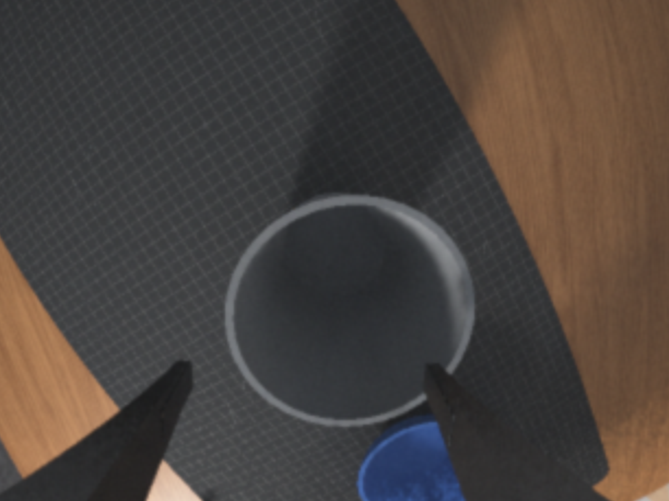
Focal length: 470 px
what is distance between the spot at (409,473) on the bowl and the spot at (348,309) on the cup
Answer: My estimate is 5.8 inches.
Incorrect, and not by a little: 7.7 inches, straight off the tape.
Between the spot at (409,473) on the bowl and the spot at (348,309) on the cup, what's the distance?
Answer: I'll go with the given 7.7 inches.
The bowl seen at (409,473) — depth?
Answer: That's 16.2 inches.
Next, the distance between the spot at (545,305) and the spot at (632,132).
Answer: It comes to 6.8 inches.
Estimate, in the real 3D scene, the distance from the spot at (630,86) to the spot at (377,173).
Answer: 9.7 inches
